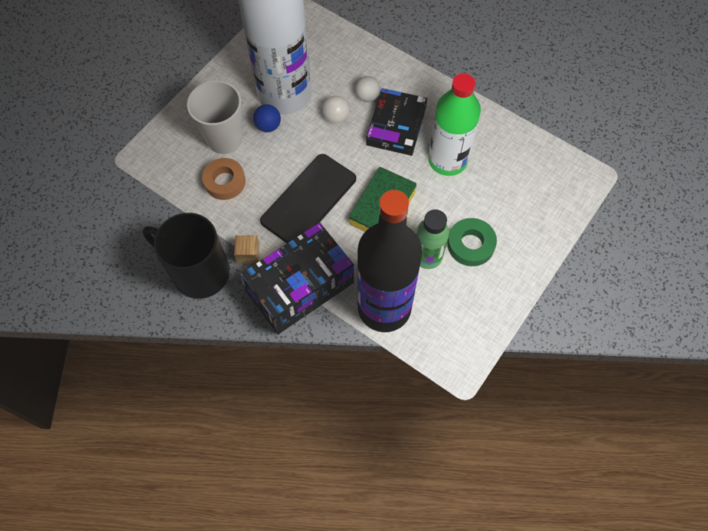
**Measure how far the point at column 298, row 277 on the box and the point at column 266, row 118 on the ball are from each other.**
~11.2 inches

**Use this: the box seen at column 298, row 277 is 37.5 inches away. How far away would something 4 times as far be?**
150 inches

